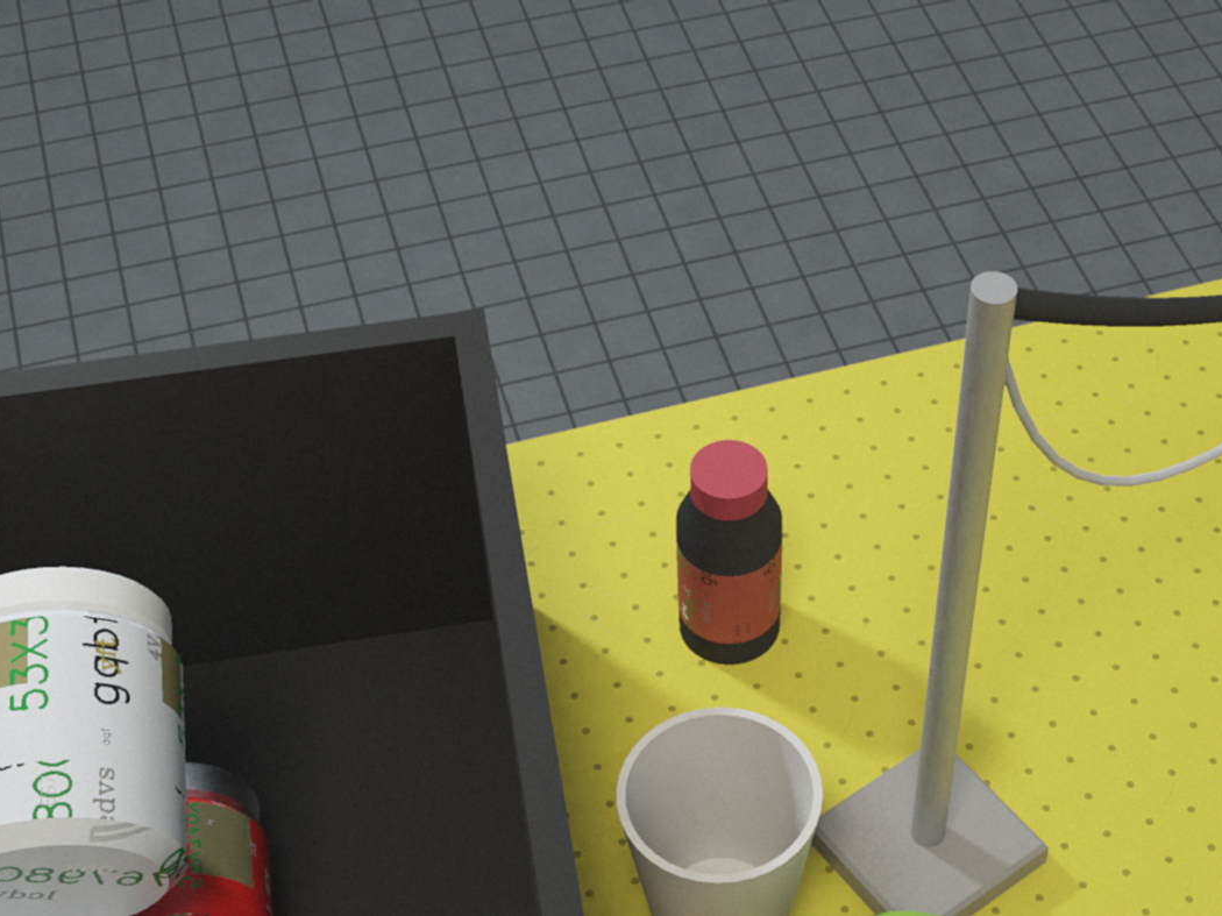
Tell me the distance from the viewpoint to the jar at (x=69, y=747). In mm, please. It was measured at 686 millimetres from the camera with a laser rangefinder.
That's 686 millimetres.
